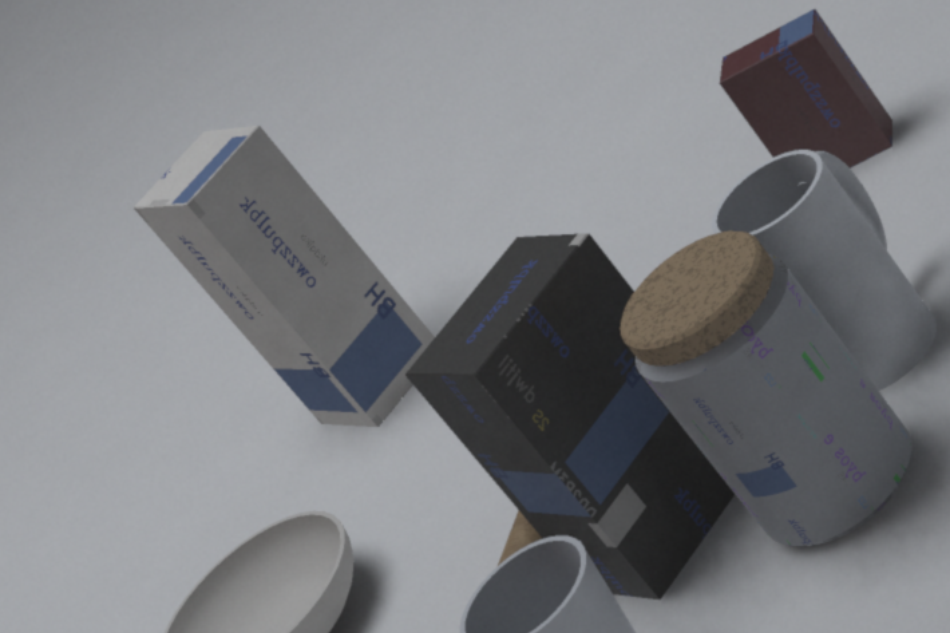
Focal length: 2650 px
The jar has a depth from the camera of 1.22 meters.
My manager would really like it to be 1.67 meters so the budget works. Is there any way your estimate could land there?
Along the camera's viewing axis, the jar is 1.22 meters out.
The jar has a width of 0.08 meters.
